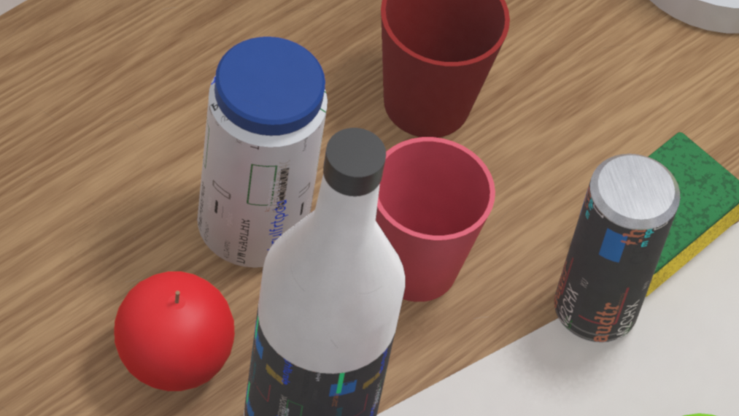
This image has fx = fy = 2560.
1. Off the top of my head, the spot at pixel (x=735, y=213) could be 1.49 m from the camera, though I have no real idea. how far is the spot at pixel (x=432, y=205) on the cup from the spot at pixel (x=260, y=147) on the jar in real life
approximately 0.16 m
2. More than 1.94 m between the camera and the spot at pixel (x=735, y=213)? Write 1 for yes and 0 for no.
0
